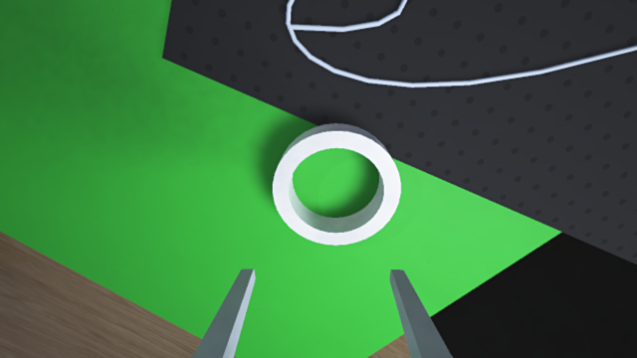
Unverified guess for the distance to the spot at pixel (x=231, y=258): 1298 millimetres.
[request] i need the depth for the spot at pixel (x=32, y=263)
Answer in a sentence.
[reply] Seen from the camera, the spot at pixel (x=32, y=263) lies at a depth of 1298 millimetres.
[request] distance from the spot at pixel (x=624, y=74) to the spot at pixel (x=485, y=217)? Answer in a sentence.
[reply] The spot at pixel (x=624, y=74) and the spot at pixel (x=485, y=217) are 140 millimetres apart.
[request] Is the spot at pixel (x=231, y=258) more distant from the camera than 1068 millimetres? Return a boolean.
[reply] false
